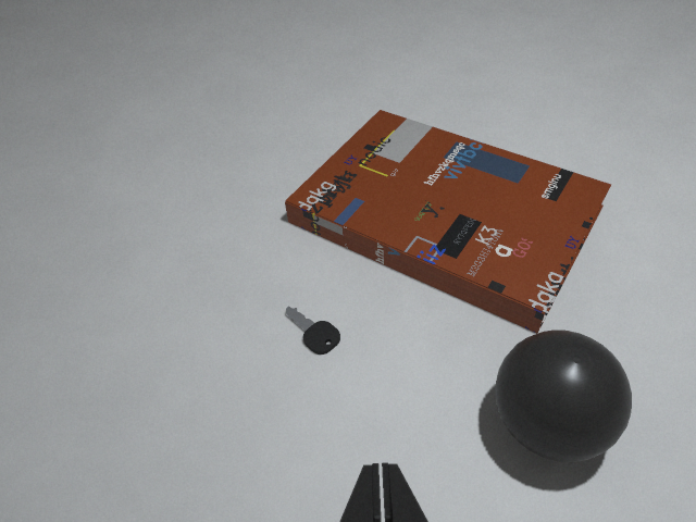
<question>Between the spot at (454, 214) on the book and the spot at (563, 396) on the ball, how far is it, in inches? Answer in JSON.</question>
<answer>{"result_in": 6.8}</answer>
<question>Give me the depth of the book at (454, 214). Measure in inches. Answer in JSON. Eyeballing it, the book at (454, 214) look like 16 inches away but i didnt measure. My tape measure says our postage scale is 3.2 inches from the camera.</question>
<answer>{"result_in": 15.7}</answer>
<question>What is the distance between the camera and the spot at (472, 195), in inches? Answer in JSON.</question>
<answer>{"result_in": 16.2}</answer>
